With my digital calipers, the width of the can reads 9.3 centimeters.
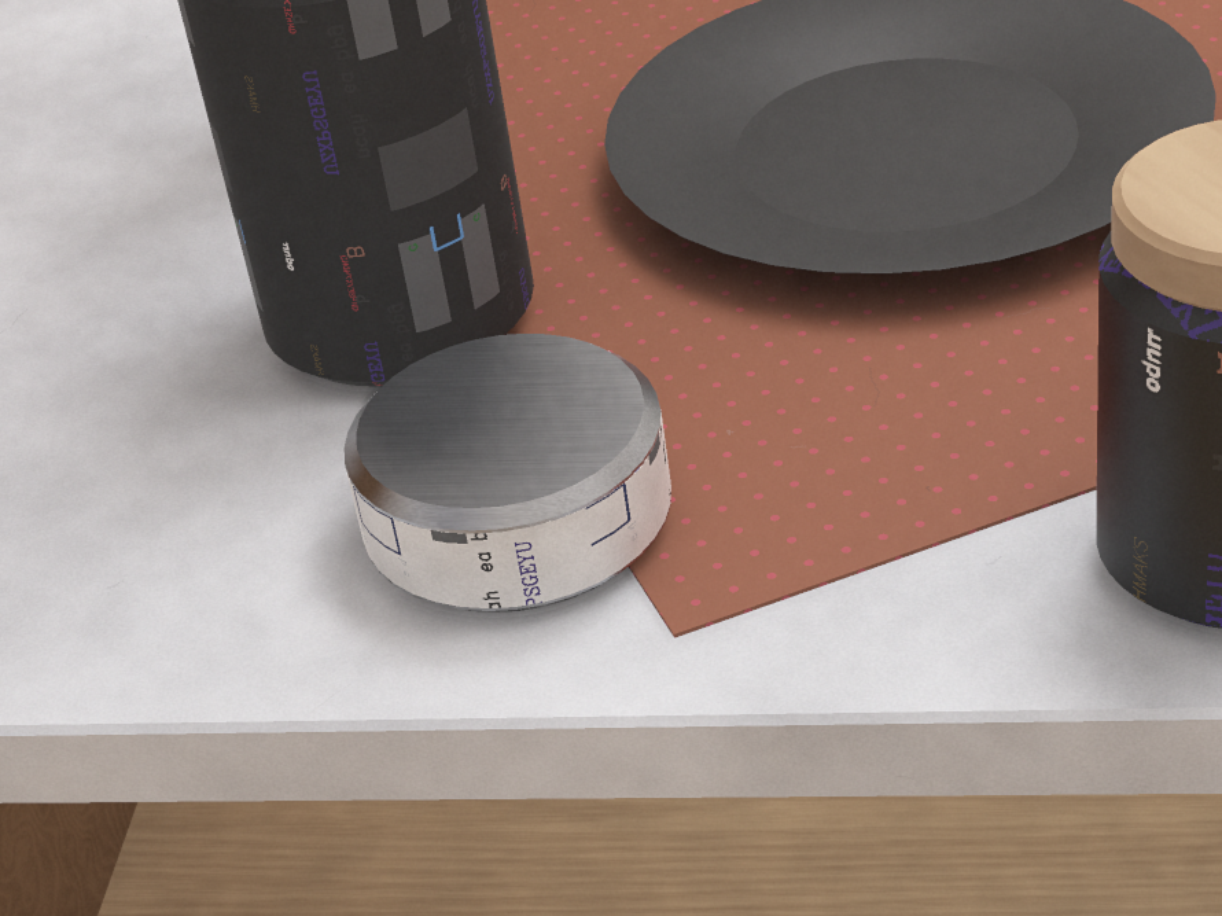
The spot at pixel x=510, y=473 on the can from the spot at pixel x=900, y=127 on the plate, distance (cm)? 27.2 centimeters
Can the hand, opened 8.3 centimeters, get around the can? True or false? false
